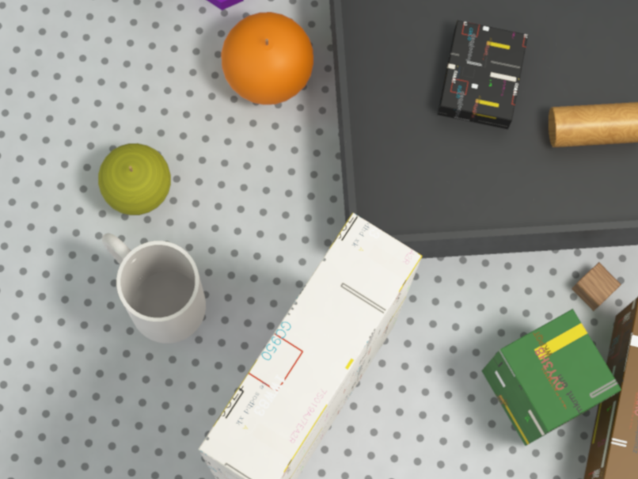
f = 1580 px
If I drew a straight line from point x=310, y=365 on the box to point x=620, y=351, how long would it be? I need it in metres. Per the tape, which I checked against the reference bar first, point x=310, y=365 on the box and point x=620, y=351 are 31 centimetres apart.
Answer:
0.31 m, going by the figure you gave.
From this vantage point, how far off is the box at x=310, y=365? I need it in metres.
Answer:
It's 0.95 m away.
